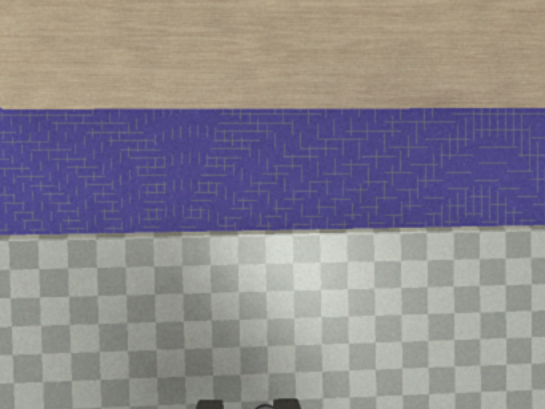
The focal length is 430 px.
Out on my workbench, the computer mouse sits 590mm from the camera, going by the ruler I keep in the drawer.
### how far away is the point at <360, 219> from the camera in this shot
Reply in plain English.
I'd say 1076mm.

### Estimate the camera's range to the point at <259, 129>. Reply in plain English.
Somewhere near 1077mm.

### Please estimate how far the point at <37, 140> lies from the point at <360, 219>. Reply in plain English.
About 792mm.

